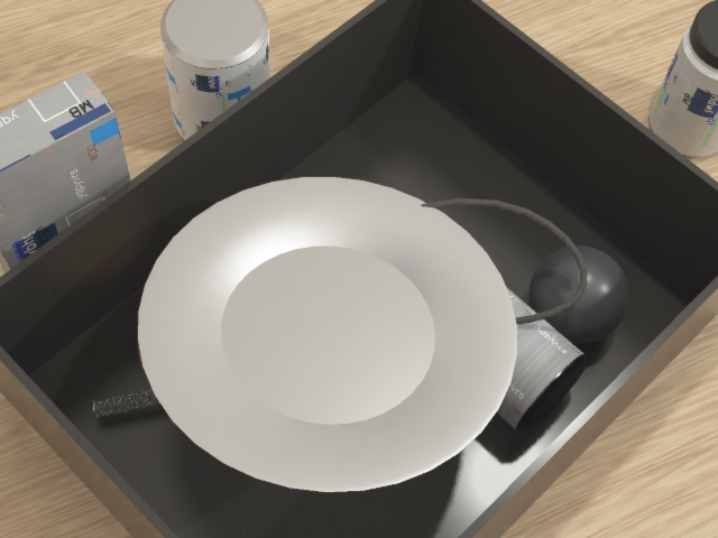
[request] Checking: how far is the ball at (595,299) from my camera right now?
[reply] 778 mm
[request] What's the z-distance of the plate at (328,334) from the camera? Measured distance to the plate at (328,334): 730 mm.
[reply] 730 mm
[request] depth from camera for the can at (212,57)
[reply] 806 mm
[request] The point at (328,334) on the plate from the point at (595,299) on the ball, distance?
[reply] 182 mm
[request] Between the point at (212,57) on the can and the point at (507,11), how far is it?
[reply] 290 mm
